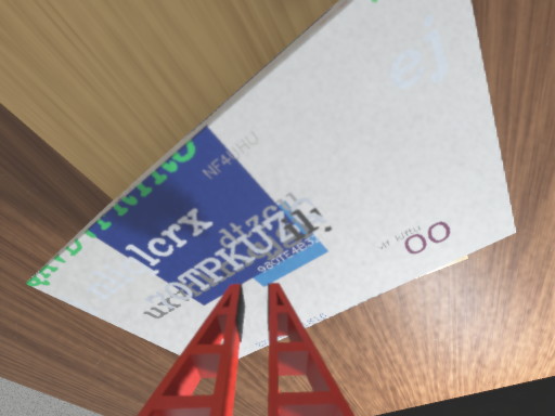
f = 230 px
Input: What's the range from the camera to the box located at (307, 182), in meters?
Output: Estimated at 0.094 m.
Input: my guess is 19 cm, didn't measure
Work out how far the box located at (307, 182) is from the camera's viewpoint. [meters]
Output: Roughly 0.094 m.
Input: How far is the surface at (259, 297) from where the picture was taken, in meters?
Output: Estimated at 0.131 m.
